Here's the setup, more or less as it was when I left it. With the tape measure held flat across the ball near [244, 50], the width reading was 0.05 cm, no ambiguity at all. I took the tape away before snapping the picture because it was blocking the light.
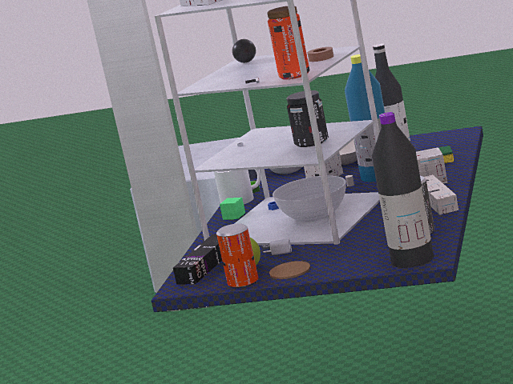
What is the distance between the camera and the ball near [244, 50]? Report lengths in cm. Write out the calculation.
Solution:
0.05 cm can't be right, so I'll go by the picture.
Real size ≈ 5.3 cm
Edges: (232, 51), (255, 51)
Apparent size = 255 - 232 = 23 px
Focal length ≈ 1320 px
Depth = focal length * real size / apparent size = 1320 * 5.3 / 23 = 304.2 cm
